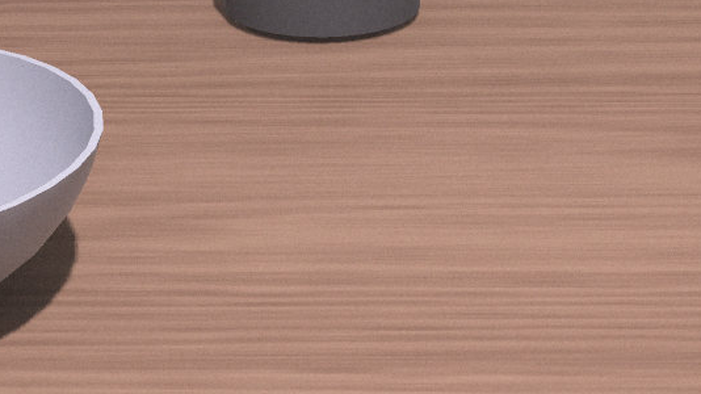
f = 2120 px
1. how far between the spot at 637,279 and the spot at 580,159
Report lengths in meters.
0.105 metres
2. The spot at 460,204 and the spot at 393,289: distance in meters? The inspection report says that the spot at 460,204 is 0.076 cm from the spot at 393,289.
About 0.076 metres, going by the photo. Is 0.076 cm a typo?
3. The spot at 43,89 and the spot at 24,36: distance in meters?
0.207 metres
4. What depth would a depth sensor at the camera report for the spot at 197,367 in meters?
0.676 metres
